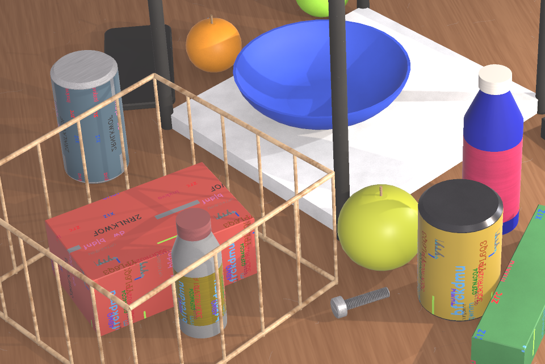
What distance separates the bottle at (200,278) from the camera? Close to 148 cm.
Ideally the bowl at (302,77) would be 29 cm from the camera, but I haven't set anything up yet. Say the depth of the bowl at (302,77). Approximately 180 cm.
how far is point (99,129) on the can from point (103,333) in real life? Close to 23 cm.
